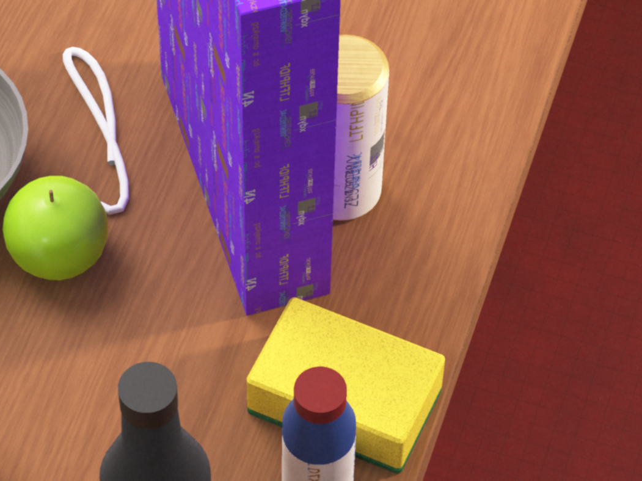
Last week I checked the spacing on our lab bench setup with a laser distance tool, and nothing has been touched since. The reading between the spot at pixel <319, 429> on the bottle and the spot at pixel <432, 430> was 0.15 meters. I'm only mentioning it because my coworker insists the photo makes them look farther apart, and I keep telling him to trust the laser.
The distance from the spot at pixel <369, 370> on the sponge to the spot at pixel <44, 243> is 0.23 meters.
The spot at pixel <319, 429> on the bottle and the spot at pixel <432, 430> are 0.15 meters apart.
